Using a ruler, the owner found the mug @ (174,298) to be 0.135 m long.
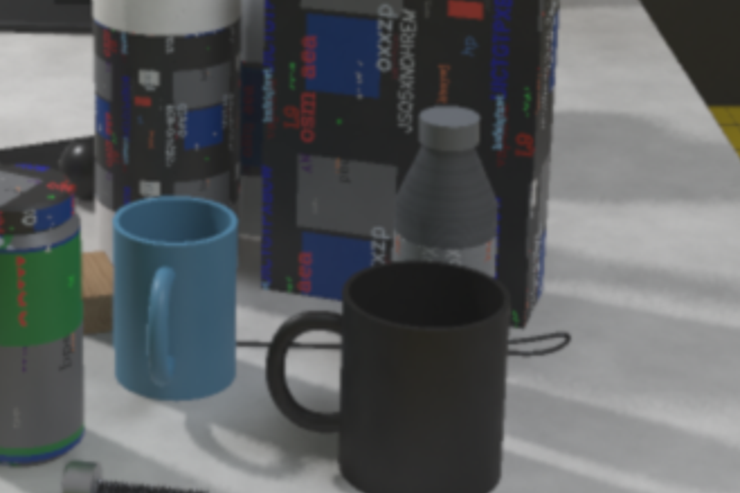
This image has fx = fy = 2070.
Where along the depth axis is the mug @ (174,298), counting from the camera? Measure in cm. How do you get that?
Real size = 13.5 cm, as given
Endpoints: (174, 196), (174, 399)
Apparent size = 399 - 196 = 203 px
Distance = focal length × real size / apparent size = 2070 × 13.5 / 203 = 137.7 cm
